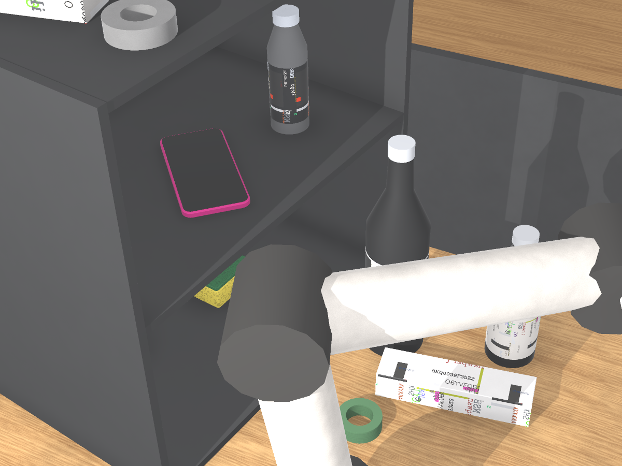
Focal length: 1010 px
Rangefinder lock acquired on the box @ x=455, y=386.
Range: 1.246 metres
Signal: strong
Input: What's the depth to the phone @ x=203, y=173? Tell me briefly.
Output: The depth is 1.195 metres.
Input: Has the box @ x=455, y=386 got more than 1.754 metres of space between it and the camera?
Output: no
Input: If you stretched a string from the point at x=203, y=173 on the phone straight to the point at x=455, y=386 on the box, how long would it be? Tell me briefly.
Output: It comes to 0.404 metres.
